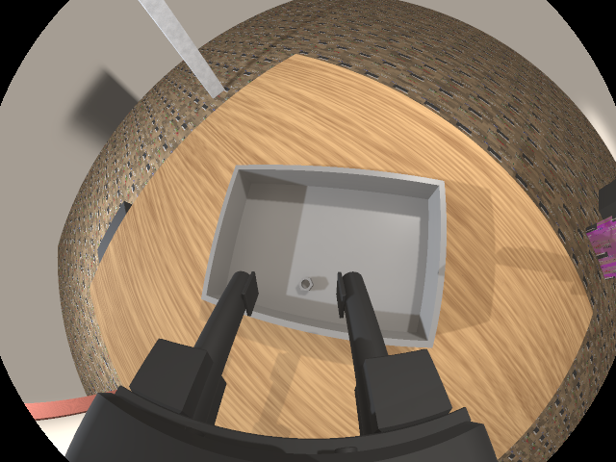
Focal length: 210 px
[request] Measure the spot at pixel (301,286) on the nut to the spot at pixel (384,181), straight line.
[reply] 5.2 in
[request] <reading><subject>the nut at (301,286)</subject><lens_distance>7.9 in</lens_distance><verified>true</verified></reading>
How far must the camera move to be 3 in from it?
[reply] 4.9 in
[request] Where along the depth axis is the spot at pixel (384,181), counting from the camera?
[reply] 7.5 in
